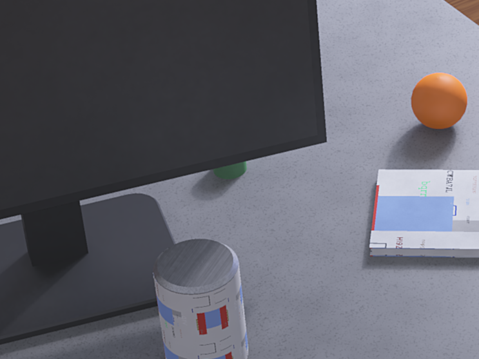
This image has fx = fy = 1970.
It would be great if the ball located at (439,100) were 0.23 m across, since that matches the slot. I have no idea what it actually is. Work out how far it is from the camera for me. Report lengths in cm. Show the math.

True size ≈ 5.6 cm
Endpoints: (410, 100), (467, 100)
Apparent size = 467 − 410 = 57 px
Depth = focal length × true size / apparent size = 1970 × 5.6 / 57 = 193.5 cm
